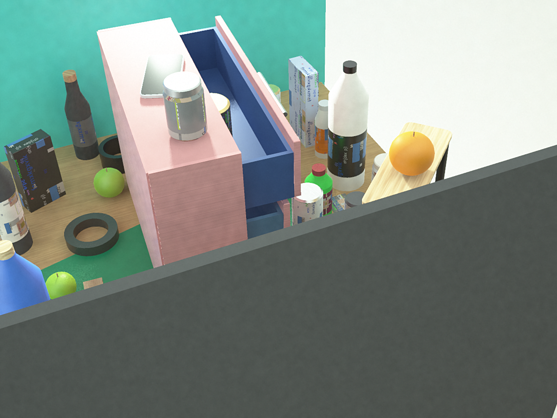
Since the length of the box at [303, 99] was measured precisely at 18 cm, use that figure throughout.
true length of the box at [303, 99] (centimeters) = 18
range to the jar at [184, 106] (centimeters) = 98
